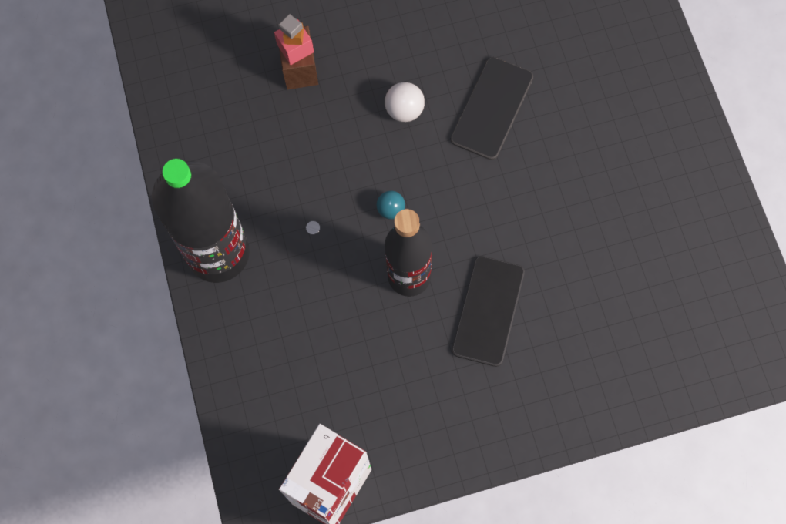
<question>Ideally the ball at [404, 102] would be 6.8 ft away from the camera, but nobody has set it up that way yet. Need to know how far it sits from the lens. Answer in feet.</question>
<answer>5.7</answer>
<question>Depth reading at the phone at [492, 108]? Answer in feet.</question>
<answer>5.9</answer>
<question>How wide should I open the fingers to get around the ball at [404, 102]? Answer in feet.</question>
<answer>0.2</answer>
